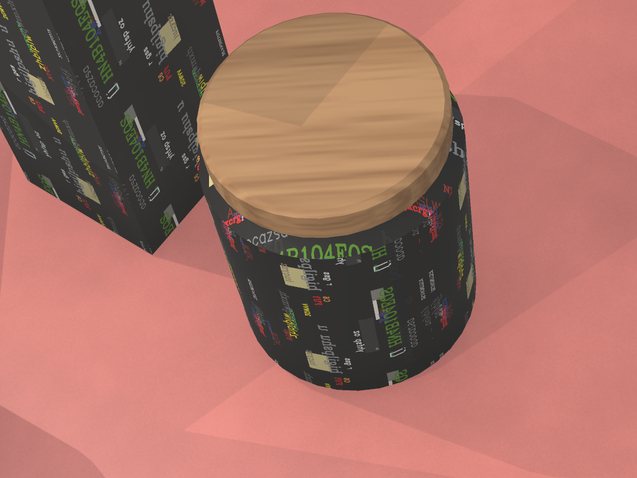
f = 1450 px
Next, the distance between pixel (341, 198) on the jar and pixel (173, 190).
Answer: 14.6 cm
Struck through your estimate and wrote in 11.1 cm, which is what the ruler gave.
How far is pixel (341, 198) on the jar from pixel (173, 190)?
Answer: 11.1 cm
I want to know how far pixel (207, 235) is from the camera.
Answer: 44.4 cm
